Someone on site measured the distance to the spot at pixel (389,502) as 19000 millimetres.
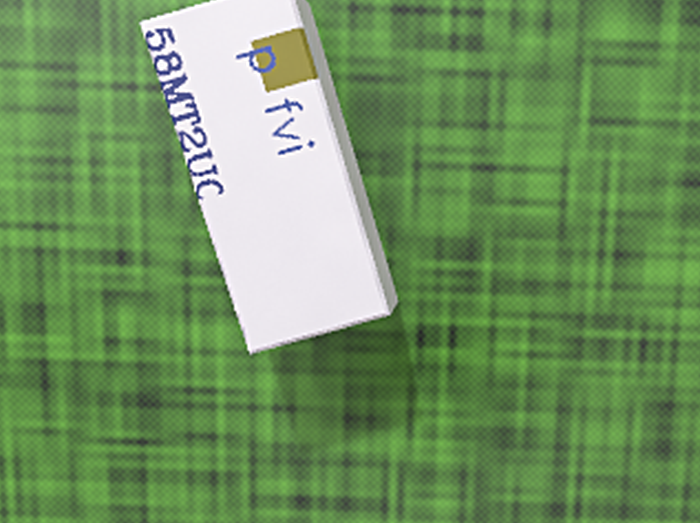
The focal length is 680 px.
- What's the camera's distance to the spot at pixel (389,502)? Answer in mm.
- It looks closer to 160 millimetres, so I'd double-check that 19000 millimetres.
